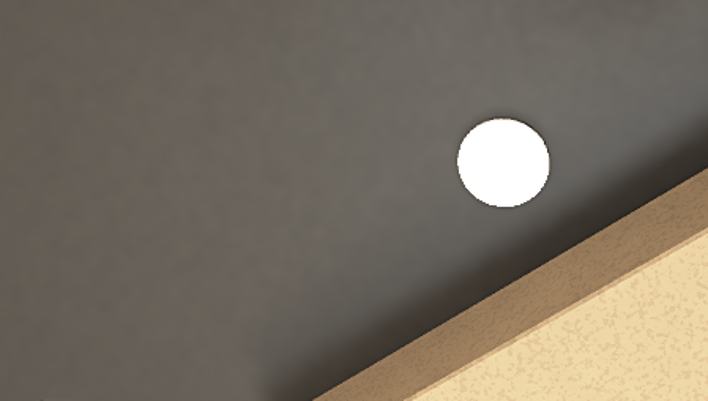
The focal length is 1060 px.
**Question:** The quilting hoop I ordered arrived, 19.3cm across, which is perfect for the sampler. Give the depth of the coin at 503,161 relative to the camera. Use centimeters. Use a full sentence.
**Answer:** The distance from the camera to the coin at 503,161 is 25.7cm.

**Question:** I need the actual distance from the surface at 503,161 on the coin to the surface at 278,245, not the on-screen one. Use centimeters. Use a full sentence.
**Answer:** Going straight from the surface at 503,161 on the coin to the surface at 278,245 covers 6.5cm.

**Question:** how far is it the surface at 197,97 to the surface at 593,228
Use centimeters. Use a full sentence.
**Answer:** The vector from the surface at 197,97 to the surface at 593,228 has a length of 10.5cm.

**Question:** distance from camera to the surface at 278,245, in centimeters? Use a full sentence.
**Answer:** Along the camera's viewing axis, the surface at 278,245 is 28.1cm out.

